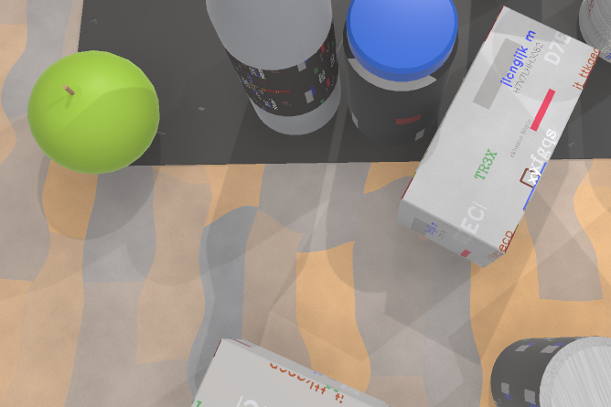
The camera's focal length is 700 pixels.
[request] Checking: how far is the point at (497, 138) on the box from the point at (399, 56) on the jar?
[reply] around 8.2 cm
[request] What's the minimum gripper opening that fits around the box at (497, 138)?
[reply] around 6.1 cm
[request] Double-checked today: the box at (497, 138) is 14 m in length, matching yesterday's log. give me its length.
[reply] 14 m can't be right. It looks like about 14.3 cm.
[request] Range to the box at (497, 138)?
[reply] around 38.4 cm
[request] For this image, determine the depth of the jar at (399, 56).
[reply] around 34 cm
